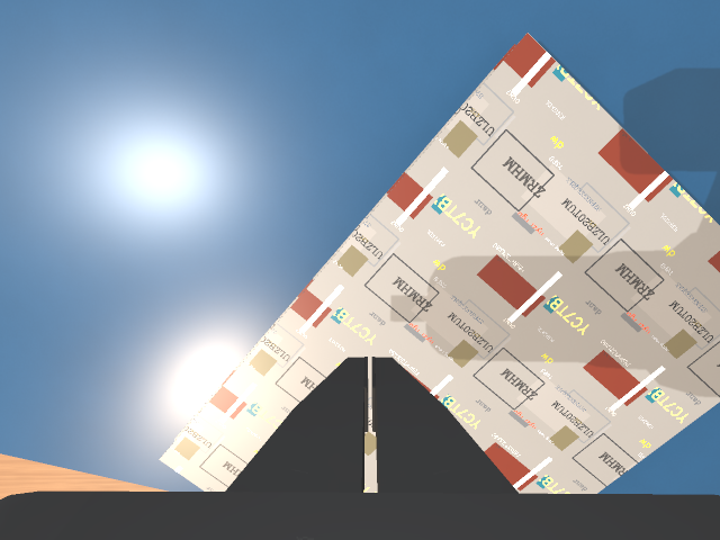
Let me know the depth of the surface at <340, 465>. 3 inches
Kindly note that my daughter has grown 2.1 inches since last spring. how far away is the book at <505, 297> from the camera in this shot 7 inches
